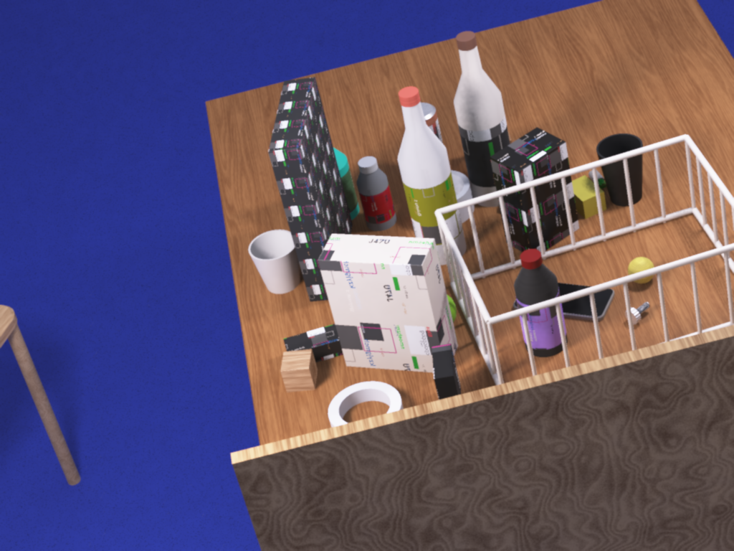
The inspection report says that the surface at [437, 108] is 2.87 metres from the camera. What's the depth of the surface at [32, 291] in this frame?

About 3.91 metres.

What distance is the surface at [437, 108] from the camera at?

2.87 metres.

